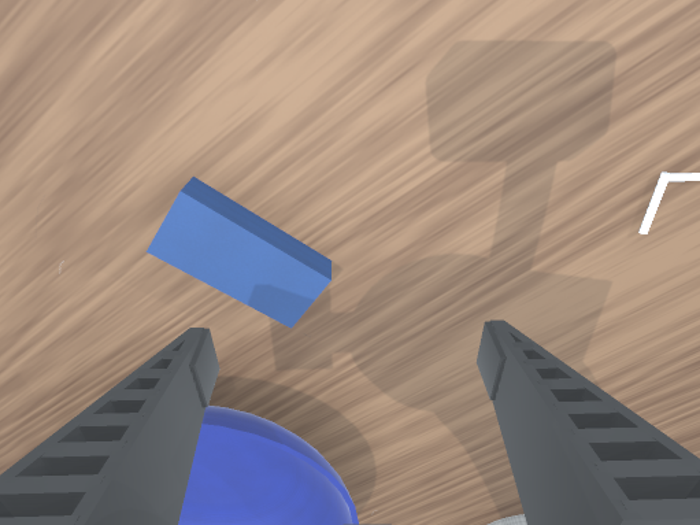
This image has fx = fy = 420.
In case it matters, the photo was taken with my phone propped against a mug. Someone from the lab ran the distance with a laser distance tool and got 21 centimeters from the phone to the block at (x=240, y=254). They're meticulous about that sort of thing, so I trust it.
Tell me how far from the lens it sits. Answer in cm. 21 centimeters
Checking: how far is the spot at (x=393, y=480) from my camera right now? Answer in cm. 34.2 centimeters
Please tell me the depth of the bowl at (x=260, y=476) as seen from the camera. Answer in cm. 32.6 centimeters
